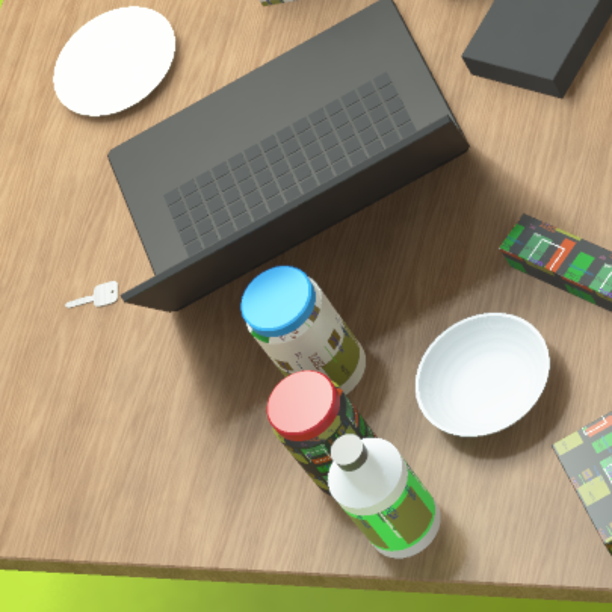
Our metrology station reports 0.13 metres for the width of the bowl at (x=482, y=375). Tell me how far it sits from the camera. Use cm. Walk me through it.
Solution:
Physical size ≈ 13.0 cm (your figure)
Edge pixels: (417, 374), (547, 374)
Size in pixels = 547 - 417 = 130 px
Focal length ≈ 2530 px
Distance = focal length × physical size / size in pixels = 2530 × 13.0 / 130 = 253.0 cm
